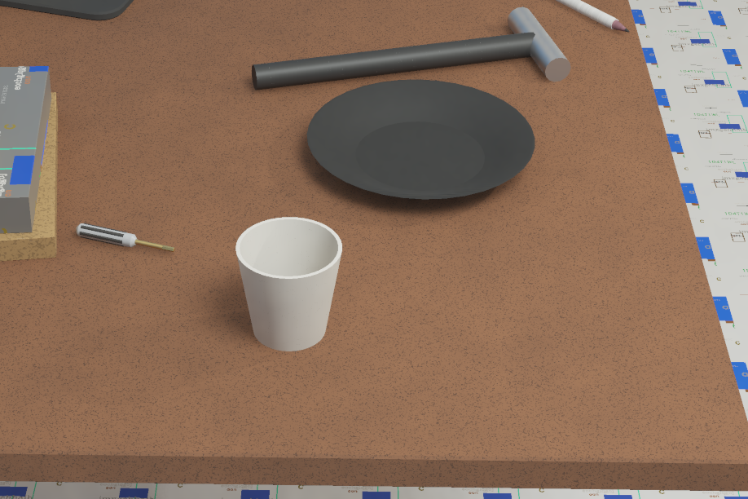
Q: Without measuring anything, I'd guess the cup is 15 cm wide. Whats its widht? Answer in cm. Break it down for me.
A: Depth ≈ 130.5 cm
Edges: (245, 292), (337, 274)
Size in pixels = √((337 − 245)² + (292 − 274)²) = 94 px
Focal length ≈ 1730 px
True size = depth × size in pixels / focal length = 130.5 × 94 / 1730 = 7.1 cm
